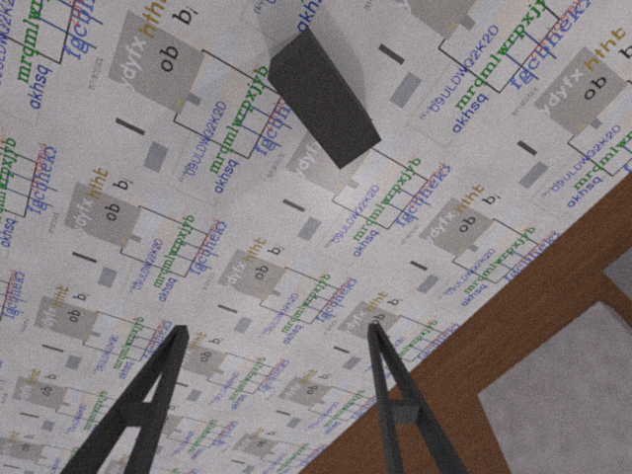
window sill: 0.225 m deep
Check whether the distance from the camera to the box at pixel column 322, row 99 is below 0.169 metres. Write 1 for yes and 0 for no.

0

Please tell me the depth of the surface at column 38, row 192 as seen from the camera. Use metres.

Estimated at 0.352 metres.

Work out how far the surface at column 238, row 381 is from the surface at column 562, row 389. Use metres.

It's about 1.415 metres.

